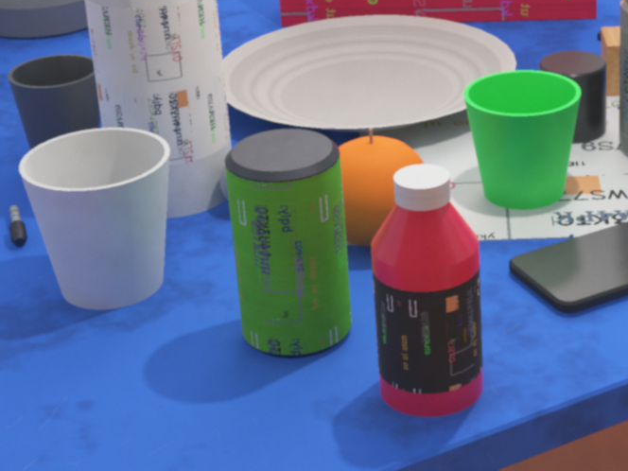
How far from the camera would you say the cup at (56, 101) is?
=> About 1123 millimeters
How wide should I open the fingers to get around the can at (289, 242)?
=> About 65 millimeters
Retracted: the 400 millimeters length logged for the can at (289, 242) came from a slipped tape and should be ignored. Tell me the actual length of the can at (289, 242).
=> About 133 millimeters
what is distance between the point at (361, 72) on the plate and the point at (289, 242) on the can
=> About 444 millimeters
